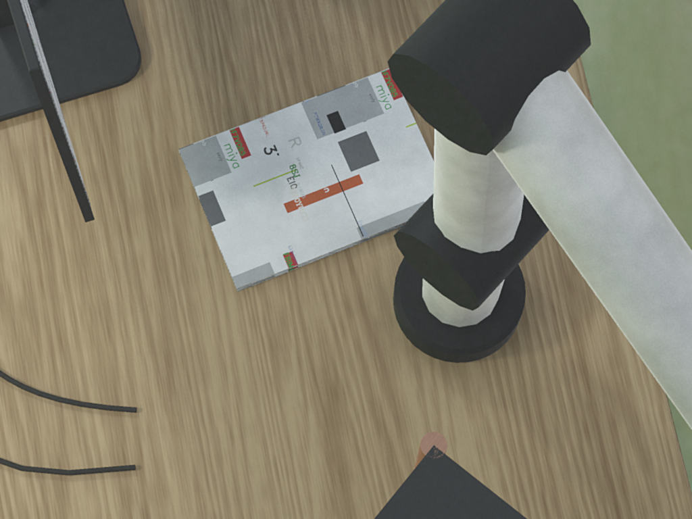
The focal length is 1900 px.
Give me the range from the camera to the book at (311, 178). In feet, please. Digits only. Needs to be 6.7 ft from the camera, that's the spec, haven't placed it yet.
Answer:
5.4
